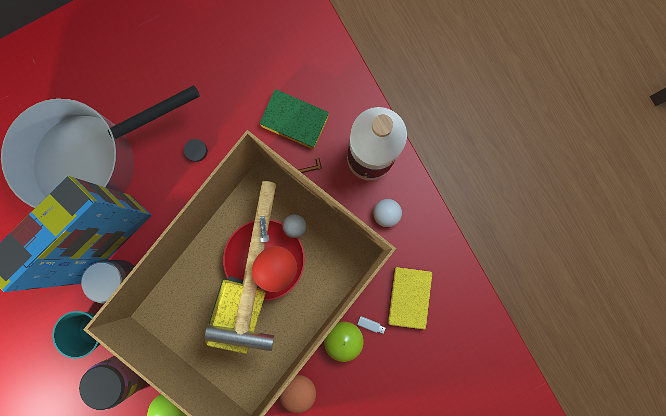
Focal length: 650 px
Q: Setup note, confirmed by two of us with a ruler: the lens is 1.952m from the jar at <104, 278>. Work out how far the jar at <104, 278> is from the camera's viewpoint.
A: 1.952m.
